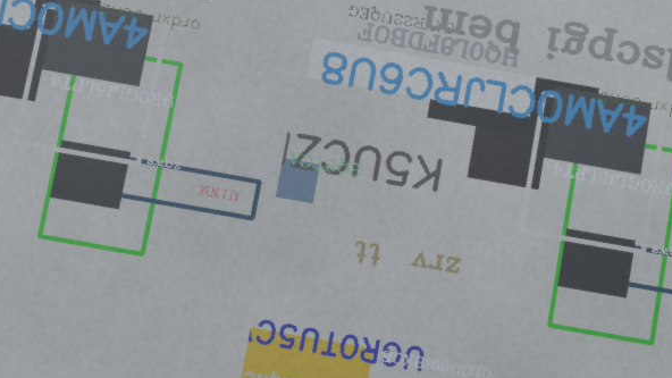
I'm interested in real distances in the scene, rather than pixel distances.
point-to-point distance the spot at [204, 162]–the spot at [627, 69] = 0.06 m
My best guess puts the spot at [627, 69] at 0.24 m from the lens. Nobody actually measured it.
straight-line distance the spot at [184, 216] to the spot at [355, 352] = 0.03 m
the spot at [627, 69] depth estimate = 0.42 m
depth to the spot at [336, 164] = 0.41 m
